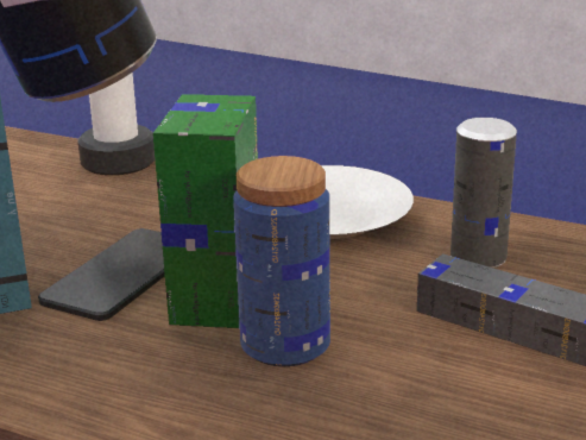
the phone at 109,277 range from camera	90 cm
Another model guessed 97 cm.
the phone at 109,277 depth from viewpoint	90 cm
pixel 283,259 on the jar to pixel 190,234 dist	10 cm
